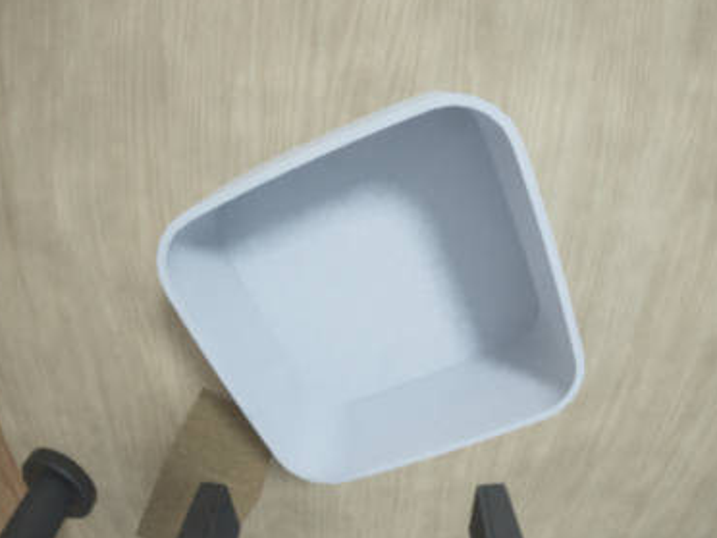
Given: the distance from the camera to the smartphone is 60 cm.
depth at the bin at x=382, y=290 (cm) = 32.5
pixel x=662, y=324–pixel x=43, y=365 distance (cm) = 51.7
